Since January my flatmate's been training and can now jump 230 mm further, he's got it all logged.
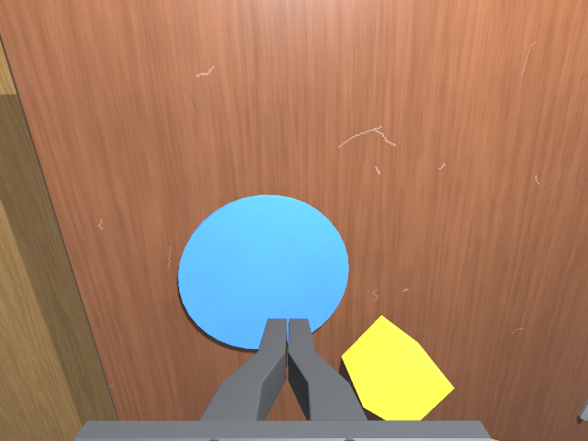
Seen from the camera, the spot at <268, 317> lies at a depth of 185 mm.
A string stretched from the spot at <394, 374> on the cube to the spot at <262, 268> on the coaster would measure 92 mm.
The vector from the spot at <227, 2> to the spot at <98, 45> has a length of 58 mm.
